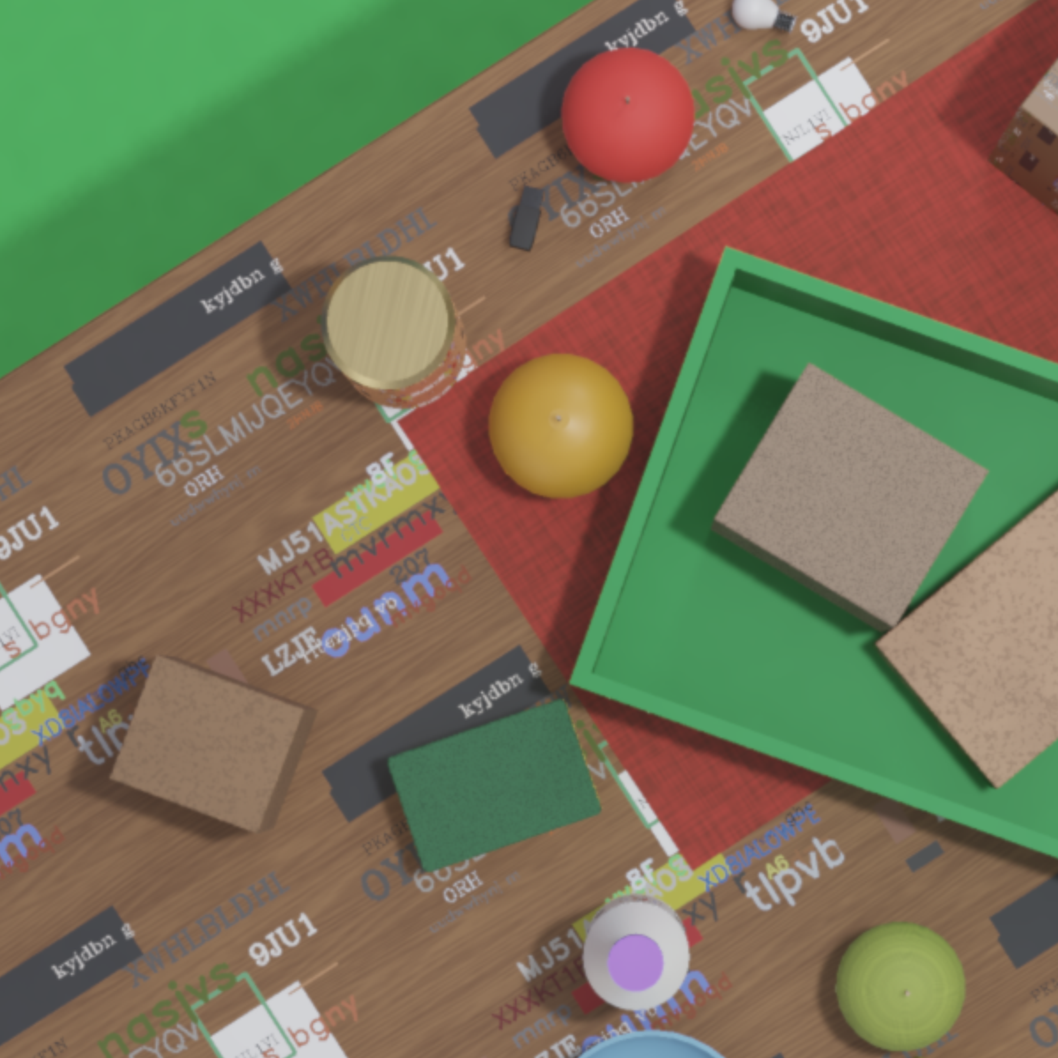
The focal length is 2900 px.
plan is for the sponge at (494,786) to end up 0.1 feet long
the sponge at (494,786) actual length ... 0.4 feet
